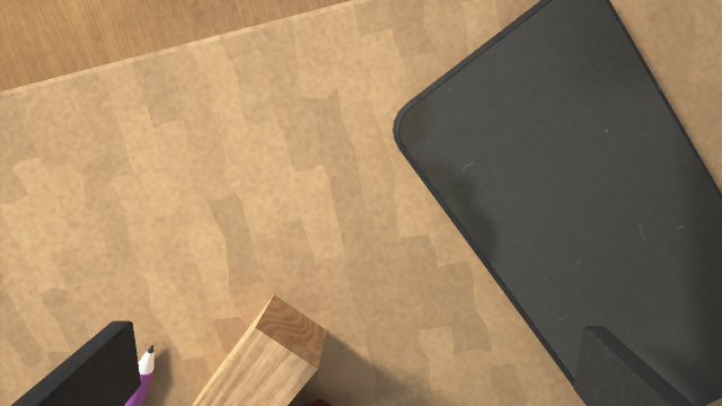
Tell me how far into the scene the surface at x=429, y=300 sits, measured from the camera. ~140 millimeters
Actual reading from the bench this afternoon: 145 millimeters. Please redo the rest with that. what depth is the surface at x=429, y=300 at 145 millimeters
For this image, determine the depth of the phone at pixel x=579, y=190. ~124 millimeters
